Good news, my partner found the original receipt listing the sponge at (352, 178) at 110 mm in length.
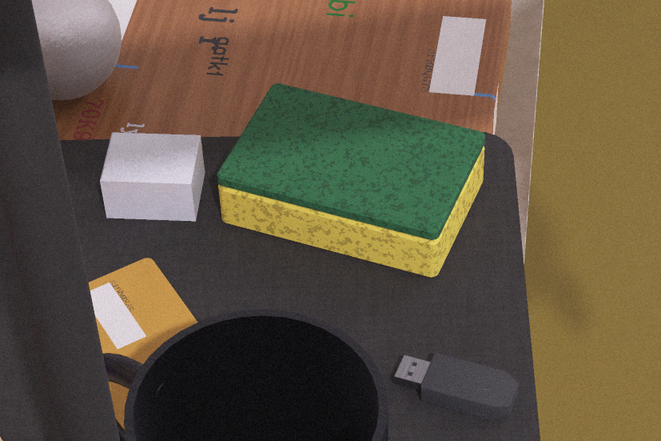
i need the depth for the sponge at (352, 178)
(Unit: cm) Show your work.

Physical size ≈ 11.0 cm (as stated)
Opposite edges: (234, 145), (469, 208)
Size in the image = sqrt((469 - 234)^2 + (208 - 145)^2) = 243 px
Focal length ≈ 1720 px
Depth = focal length * physical size / size in the image = 1720 * 11.0 / 243 = 77.9 cm
